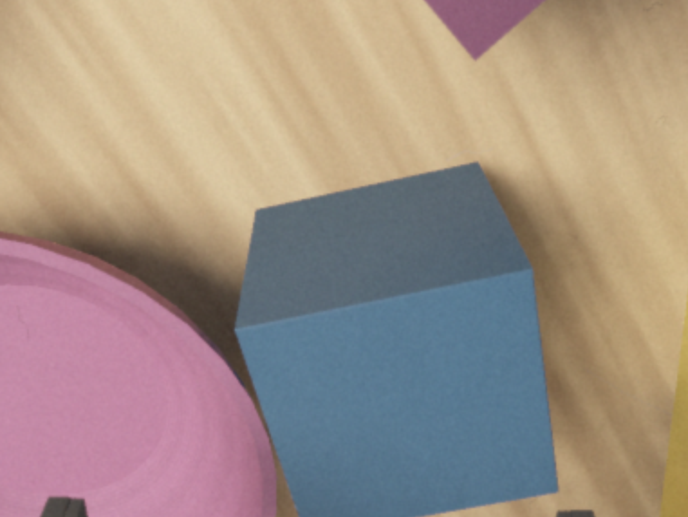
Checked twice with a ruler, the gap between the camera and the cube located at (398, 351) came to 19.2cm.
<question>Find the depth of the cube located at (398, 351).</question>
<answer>The depth is 19.2cm.</answer>
